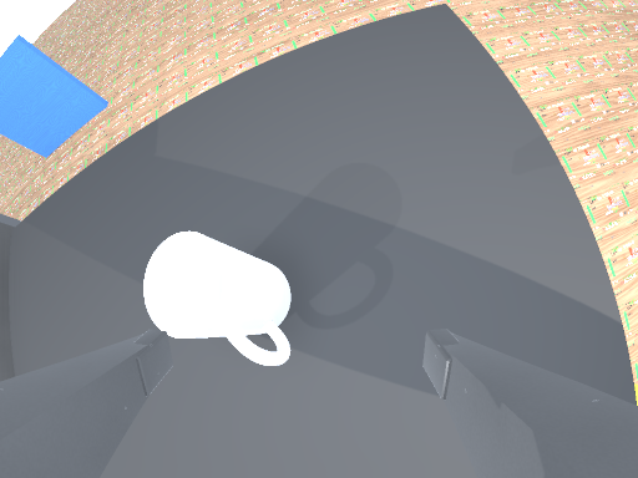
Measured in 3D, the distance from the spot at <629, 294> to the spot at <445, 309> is 95.8 cm.
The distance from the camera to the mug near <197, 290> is 25.6 cm.
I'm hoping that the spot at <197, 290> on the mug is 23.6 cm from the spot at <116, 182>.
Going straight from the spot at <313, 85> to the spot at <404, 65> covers 10.3 cm.
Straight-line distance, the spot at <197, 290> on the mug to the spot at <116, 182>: 25.3 cm.
